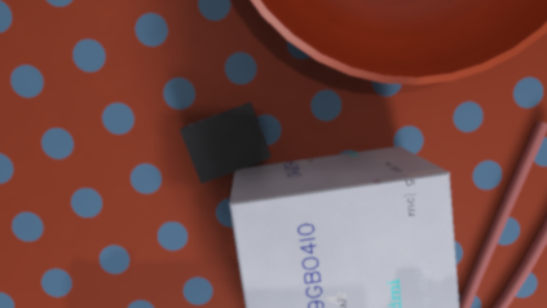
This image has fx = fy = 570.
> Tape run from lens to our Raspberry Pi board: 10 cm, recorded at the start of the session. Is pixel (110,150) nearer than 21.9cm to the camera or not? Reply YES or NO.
NO.
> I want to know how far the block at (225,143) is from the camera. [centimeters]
About 27.5cm.
